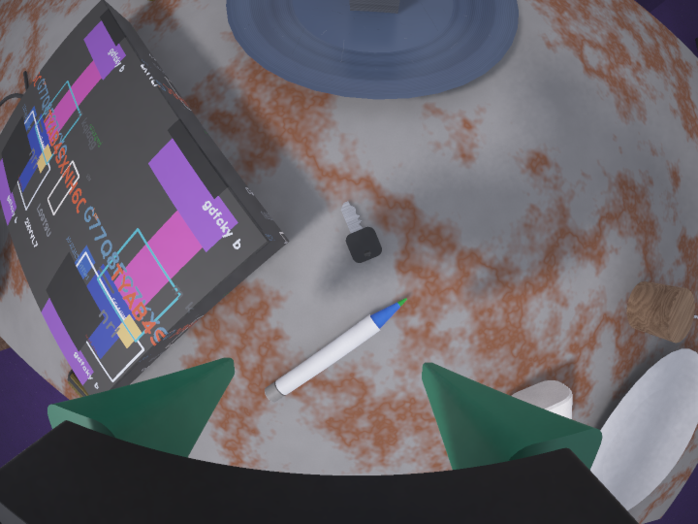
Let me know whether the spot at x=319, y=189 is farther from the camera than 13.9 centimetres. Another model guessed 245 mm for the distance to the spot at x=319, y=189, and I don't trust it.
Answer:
Yep
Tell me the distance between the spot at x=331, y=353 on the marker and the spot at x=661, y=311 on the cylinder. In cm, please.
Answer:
Approximately 22.9 centimetres
